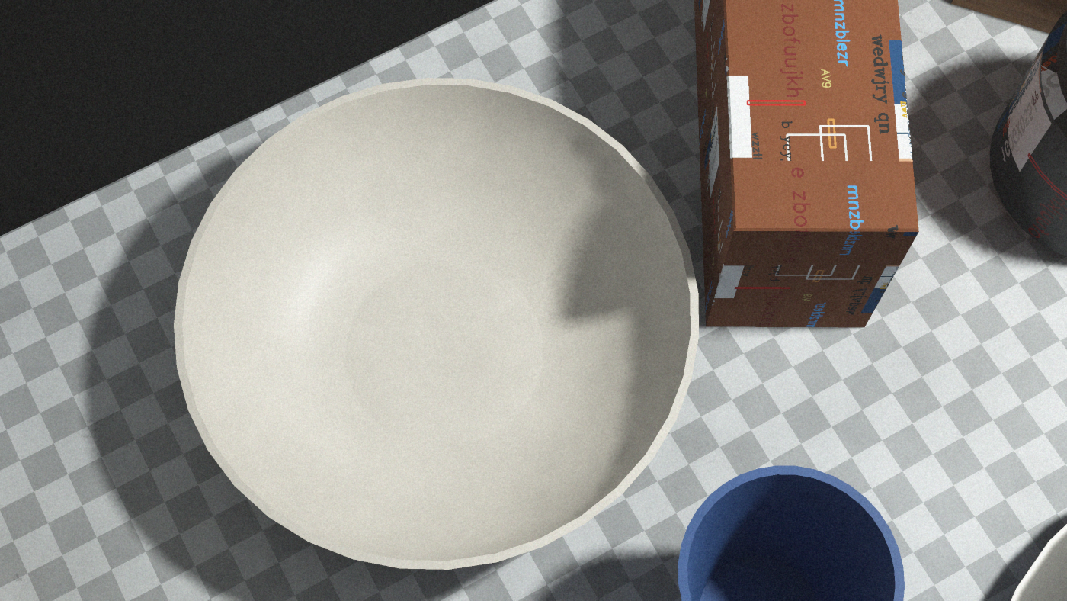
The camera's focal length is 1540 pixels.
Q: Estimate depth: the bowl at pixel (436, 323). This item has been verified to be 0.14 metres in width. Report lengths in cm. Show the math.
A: Real span ≈ 14.0 cm (given)
Opposite edges: (174, 323), (698, 323)
Span in pixels = 698 - 174 = 524 px
Depth = focal length * real span / span in pixels = 1540 * 14.0 / 524 = 41.1 cm
